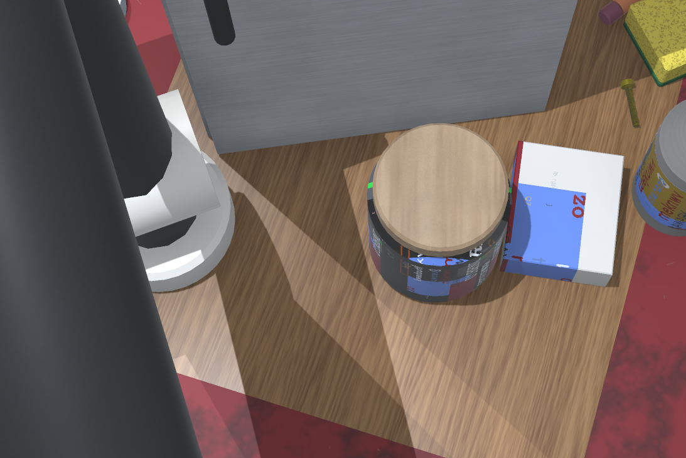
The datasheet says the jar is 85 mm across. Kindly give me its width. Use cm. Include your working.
Physical span = 8.5 cm (your figure)
So the width is 8.5 cm.
